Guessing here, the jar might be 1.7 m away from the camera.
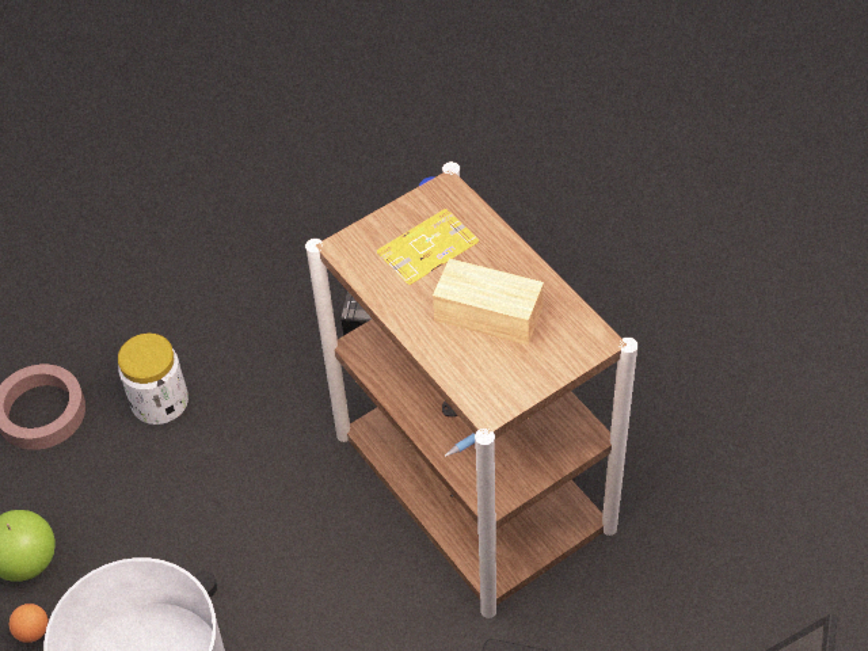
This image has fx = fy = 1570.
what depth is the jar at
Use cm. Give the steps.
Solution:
Real span ≈ 10.7 cm
Edges: (138, 334), (167, 421)
Apparent span = √((167 − 138)² + (421 − 334)²) = 92 px
Depth = focal length × real span ÷ apparent span = 1570 × 10.7 ÷ 92 = 182.6 cm
